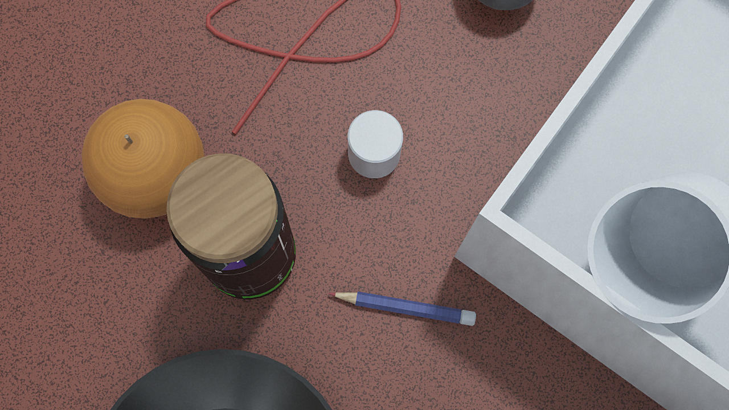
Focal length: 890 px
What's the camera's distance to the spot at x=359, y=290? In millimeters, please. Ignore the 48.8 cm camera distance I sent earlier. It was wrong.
577 millimeters
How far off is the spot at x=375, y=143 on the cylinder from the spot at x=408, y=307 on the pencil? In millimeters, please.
106 millimeters
